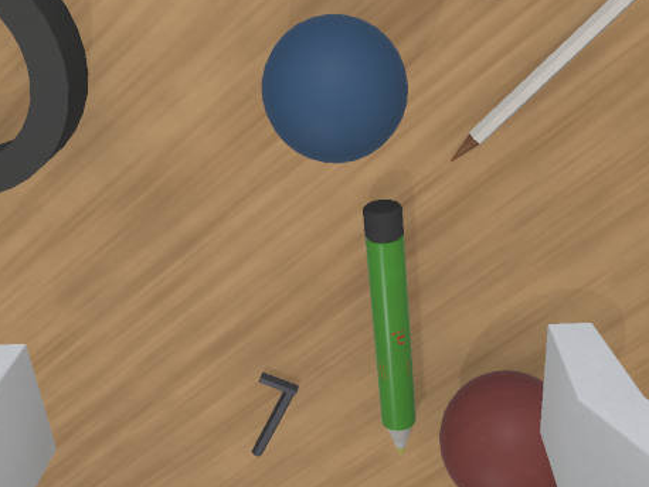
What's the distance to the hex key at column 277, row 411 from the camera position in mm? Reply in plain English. 392 mm, roughly.
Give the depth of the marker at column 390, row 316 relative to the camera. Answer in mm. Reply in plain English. I'd estimate 348 mm.
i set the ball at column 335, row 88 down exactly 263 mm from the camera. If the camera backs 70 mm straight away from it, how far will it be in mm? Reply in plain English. That comes to 333 mm.
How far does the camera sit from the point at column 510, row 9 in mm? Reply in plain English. That's 302 mm.
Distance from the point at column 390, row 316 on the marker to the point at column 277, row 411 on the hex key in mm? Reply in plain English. I get 88 mm.
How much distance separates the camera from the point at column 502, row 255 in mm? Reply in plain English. 352 mm.
